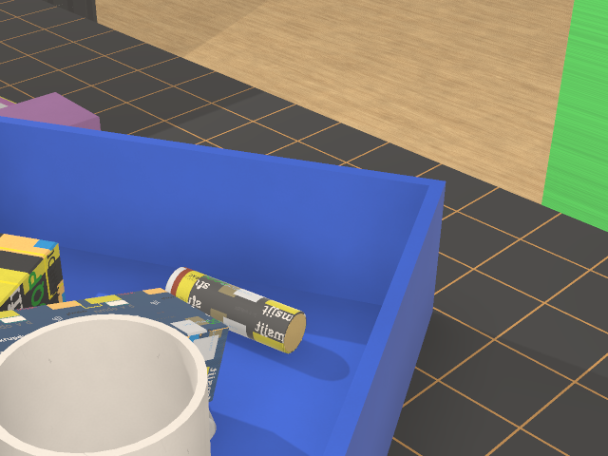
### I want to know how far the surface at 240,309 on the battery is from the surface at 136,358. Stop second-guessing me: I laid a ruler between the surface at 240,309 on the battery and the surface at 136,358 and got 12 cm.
12 cm

